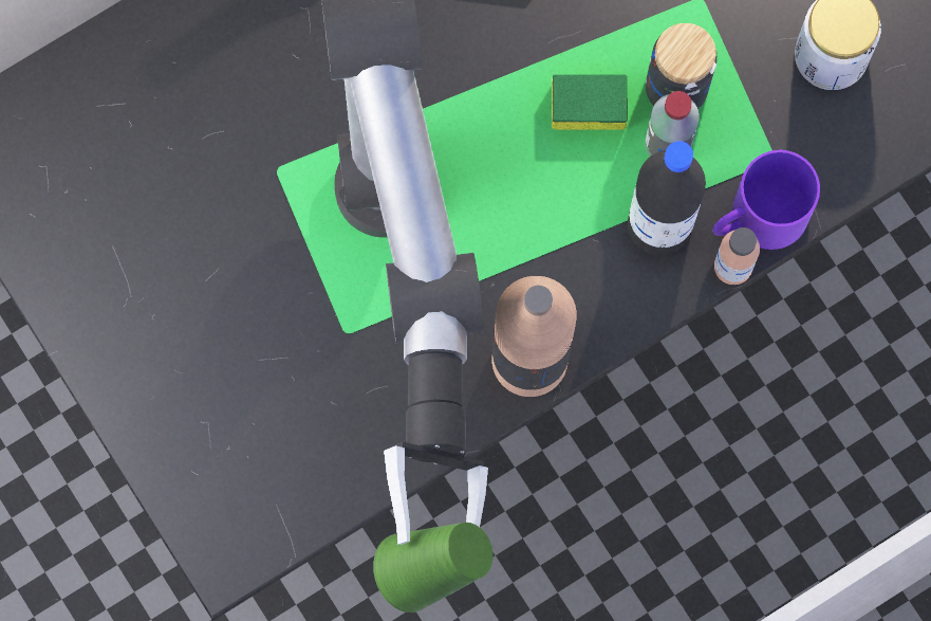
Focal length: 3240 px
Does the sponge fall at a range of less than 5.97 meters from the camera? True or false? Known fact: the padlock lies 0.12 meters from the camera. True
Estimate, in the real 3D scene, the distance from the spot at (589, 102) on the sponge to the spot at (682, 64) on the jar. 0.15 meters
